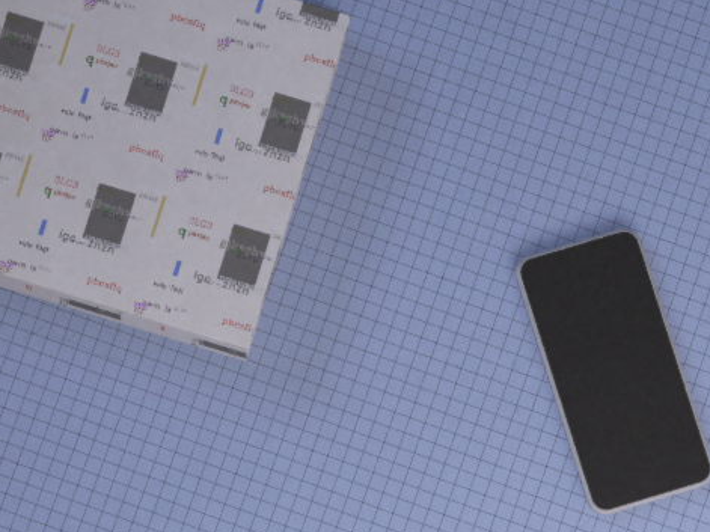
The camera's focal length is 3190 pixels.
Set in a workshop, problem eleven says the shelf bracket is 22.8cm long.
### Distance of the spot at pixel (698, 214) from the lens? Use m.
1.76 metres.

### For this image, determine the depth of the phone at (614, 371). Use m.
1.73 metres.

